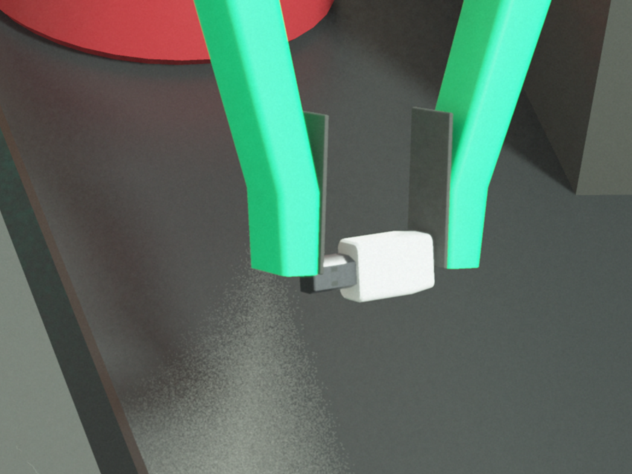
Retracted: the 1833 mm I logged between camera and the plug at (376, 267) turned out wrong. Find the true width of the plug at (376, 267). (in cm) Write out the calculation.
Depth ≈ 76.3 cm
Endpoints: (361, 236), (371, 299)
Apparent size = √((371 - 361)² + (299 - 236)²) = 64 px
Focal length ≈ 3150 px
Physical size = depth · apparent size / focal length = 76.3 · 64 / 3150 = 1.6 cm
